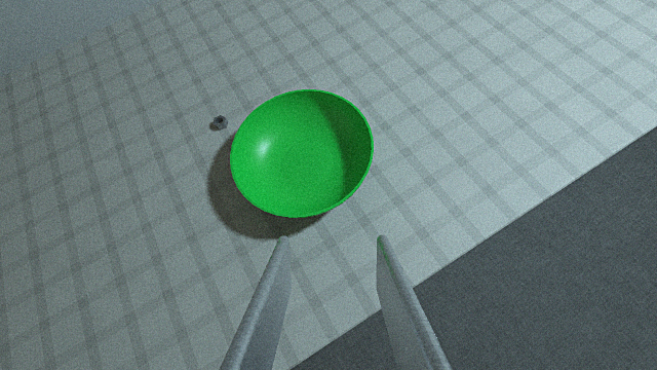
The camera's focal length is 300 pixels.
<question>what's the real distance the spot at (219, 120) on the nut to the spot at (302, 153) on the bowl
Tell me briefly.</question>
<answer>Just about 154 mm.</answer>
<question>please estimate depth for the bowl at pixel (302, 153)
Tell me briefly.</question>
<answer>446 mm or so.</answer>
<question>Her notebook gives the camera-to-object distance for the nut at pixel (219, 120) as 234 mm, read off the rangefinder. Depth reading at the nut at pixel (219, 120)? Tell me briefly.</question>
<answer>Depth: 234 mm.</answer>
